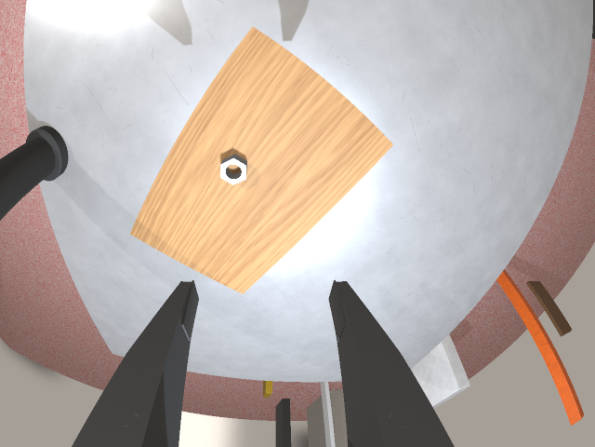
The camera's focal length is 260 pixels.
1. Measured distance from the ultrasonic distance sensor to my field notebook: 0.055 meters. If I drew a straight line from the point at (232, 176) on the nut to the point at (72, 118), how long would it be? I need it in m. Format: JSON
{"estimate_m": 0.257}
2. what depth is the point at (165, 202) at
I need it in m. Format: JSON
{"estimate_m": 0.345}
